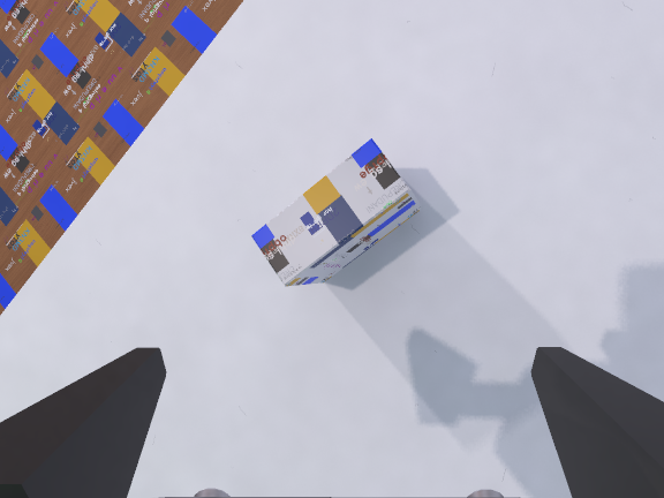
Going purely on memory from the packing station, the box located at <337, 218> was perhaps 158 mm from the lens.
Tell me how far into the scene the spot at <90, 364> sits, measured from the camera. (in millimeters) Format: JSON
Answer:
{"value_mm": 302}
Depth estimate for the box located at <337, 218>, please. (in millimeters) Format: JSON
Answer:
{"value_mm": 195}
